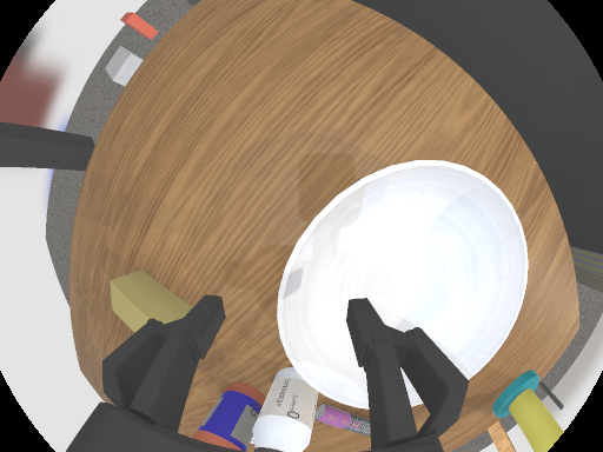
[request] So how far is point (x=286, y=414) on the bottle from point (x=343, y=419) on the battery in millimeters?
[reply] I'd say 90mm.
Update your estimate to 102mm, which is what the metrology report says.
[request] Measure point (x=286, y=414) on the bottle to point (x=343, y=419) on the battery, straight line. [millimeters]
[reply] The stated value is 102mm.
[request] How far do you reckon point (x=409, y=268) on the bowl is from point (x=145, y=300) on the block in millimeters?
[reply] It comes to 261mm.
